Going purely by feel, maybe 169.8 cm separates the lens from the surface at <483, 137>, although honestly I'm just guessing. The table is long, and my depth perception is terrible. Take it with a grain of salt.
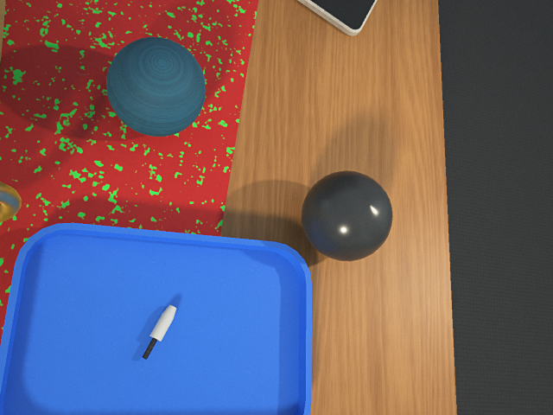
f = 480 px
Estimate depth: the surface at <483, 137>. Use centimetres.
127.9 cm.
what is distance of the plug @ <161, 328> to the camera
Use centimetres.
31.4 cm.
